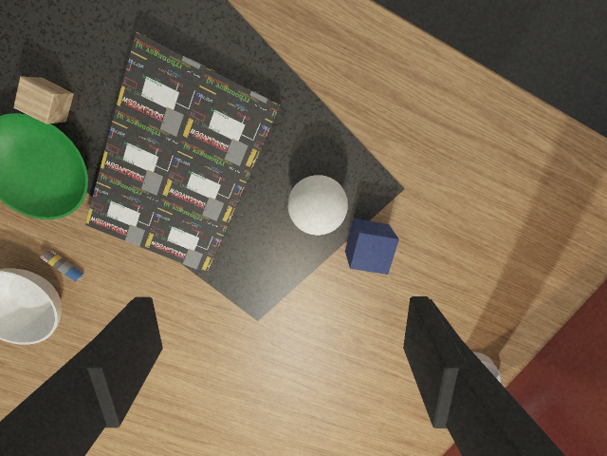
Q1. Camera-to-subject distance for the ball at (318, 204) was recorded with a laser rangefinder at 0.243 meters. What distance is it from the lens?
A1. Depth: 0.243 meters.

